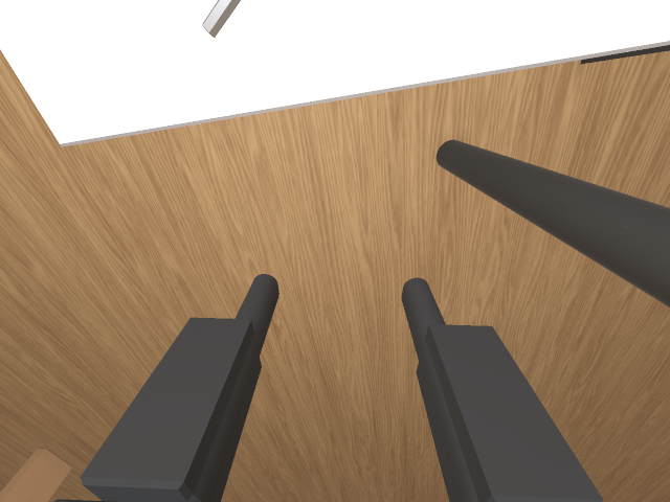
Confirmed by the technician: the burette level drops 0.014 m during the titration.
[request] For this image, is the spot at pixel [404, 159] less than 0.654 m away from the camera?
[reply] No
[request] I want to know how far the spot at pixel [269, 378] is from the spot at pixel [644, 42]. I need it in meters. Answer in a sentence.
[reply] A string stretched from the spot at pixel [269, 378] to the spot at pixel [644, 42] would measure 1.617 m.
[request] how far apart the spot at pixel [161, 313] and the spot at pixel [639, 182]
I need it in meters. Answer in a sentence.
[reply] The Euclidean distance from the spot at pixel [161, 313] to the spot at pixel [639, 182] measures 1.94 m.
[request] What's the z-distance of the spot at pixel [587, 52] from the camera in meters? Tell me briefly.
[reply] The depth of the spot at pixel [587, 52] is 0.15 m.
